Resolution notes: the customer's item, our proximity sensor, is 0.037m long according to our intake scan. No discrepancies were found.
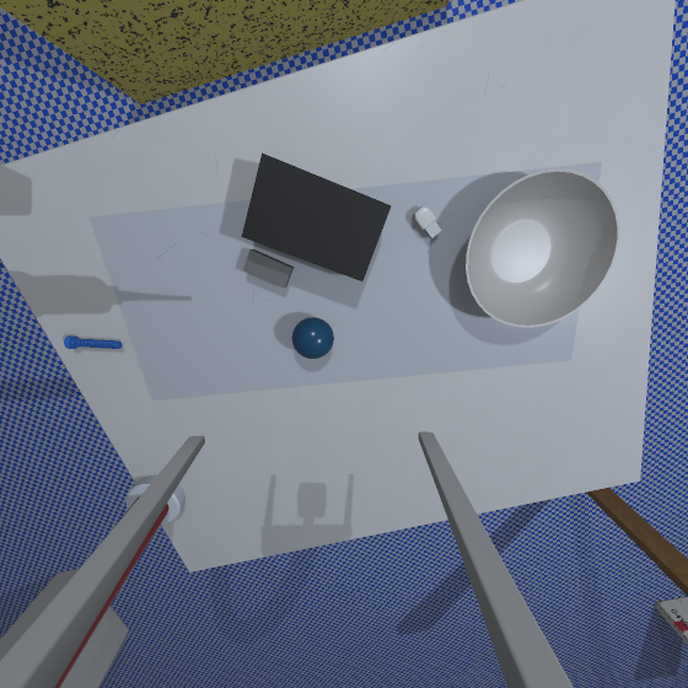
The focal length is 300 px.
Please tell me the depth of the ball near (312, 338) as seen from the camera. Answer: 0.381m.
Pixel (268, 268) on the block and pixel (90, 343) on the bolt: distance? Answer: 0.281m.
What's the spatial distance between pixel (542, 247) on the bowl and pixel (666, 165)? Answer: 0.991m.
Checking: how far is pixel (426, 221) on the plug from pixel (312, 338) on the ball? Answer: 0.204m.
